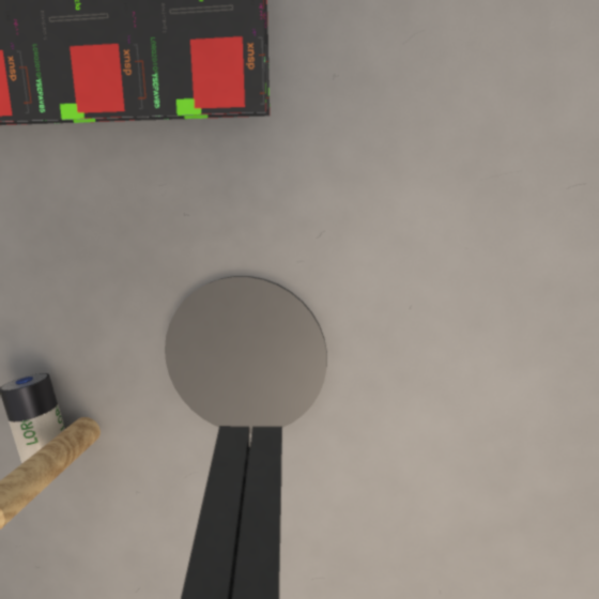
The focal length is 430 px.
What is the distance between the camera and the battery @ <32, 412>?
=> The camera is 24.6 centimetres from the battery @ <32, 412>.
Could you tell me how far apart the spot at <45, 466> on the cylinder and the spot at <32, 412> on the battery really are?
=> About 3.8 centimetres.
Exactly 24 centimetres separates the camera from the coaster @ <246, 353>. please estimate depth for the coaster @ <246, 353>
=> According to the information above, 24 centimetres.
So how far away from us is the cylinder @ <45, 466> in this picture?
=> 22 centimetres.
